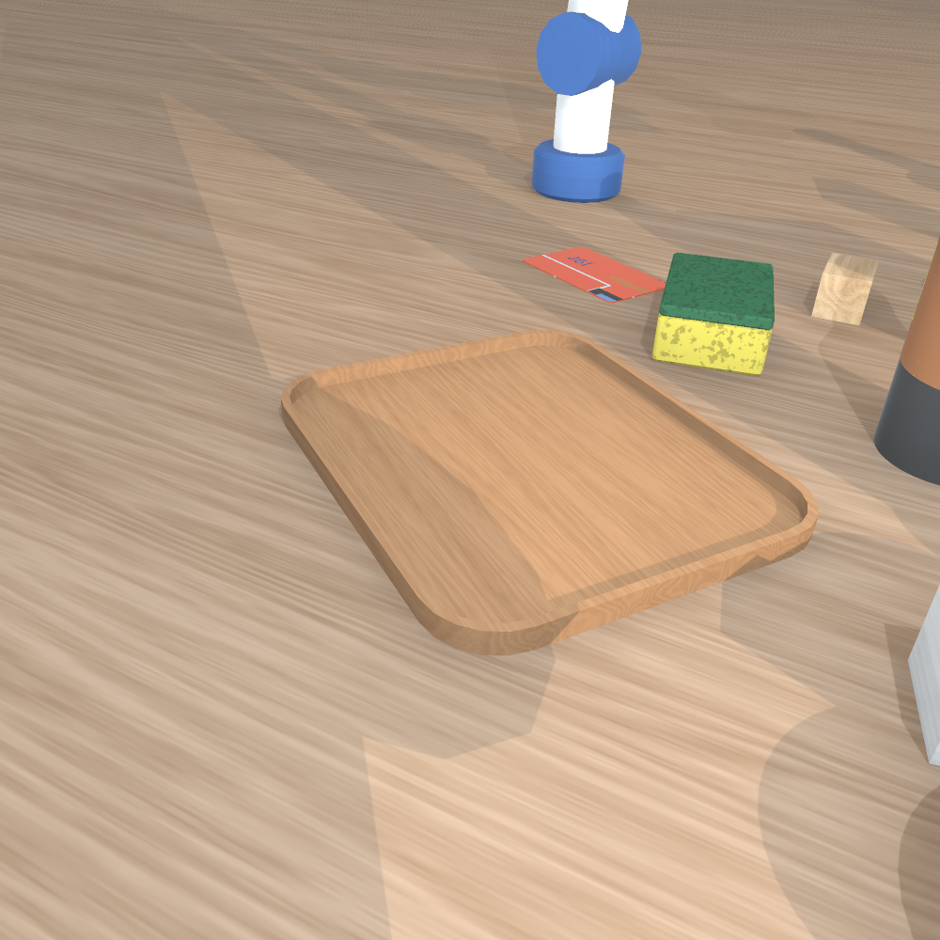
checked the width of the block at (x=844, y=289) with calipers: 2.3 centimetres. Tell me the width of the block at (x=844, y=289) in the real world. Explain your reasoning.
Actual span = 2.3 cm, as given
So the width is 2.3 cm.
